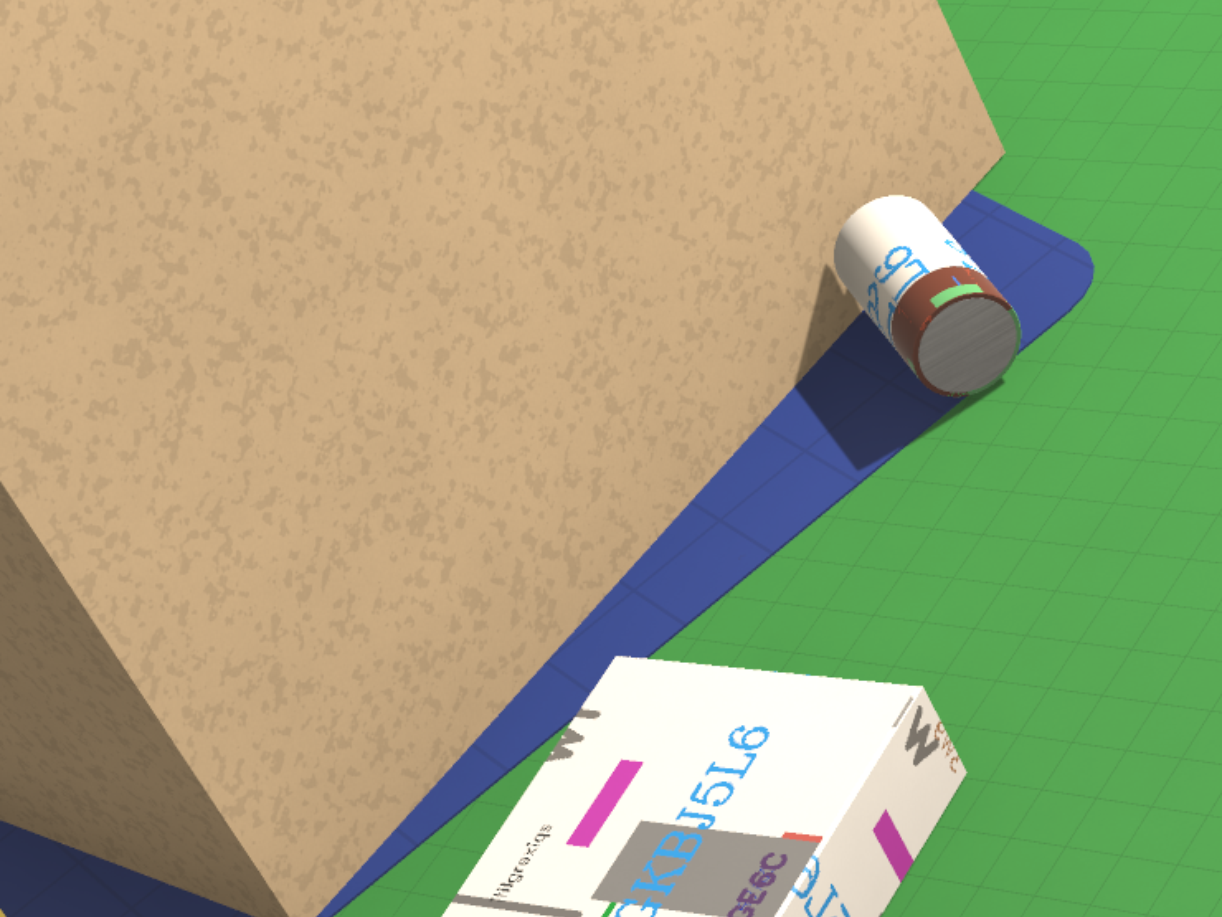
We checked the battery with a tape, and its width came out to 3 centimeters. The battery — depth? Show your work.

Actual span = 3.0 cm (your figure)
Edge pixels: (882, 333), (970, 258)
Span in pixels = sqrt((970 - 882)^2 + (333 - 258)^2) = 116 px
Focal length: about 4820 px
Distance = focal length * actual span / span in pixels = 4820 * 3.0 / 116 = 124.7 cm
